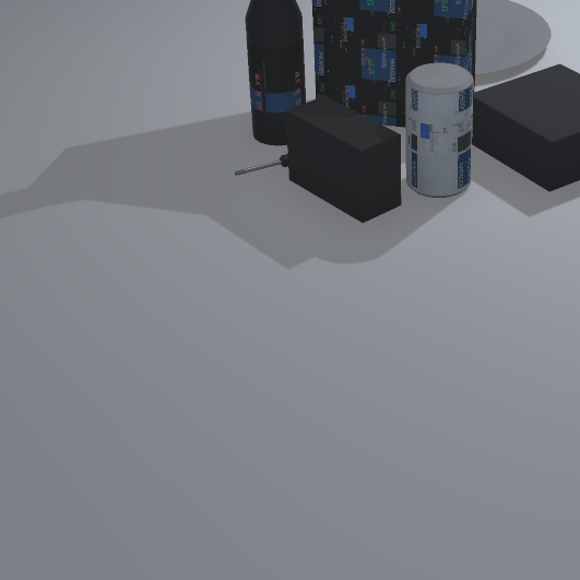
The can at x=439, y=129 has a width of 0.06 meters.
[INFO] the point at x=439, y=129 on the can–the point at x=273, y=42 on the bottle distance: 0.2 meters
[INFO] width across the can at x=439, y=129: 0.06 meters
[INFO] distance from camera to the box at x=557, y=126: 1.31 meters
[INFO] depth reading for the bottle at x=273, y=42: 1.35 meters
